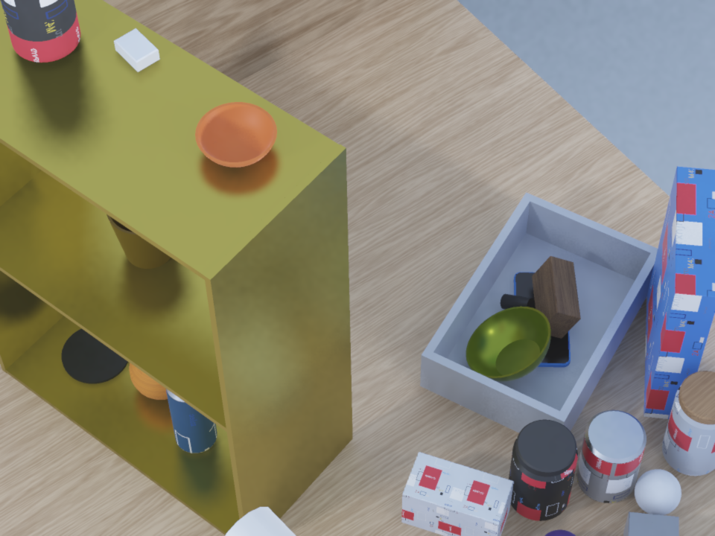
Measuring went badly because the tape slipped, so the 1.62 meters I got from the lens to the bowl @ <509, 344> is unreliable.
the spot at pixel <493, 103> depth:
2.47 meters
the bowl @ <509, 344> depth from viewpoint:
2.21 meters
